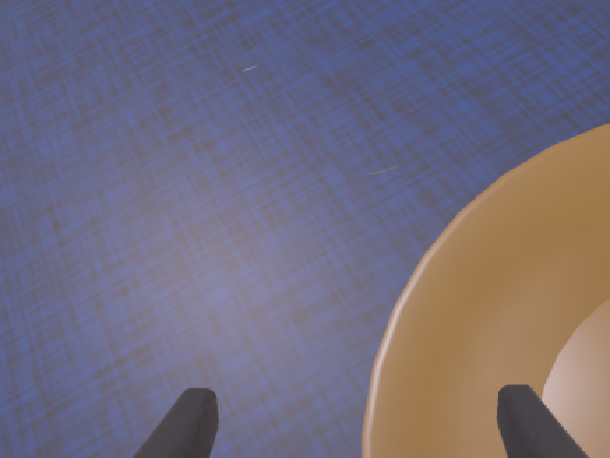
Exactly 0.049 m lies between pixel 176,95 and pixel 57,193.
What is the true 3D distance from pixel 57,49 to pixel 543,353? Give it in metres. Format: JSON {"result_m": 0.201}
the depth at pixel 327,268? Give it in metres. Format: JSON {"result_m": 0.173}
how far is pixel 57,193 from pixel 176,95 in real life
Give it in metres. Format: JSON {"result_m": 0.049}
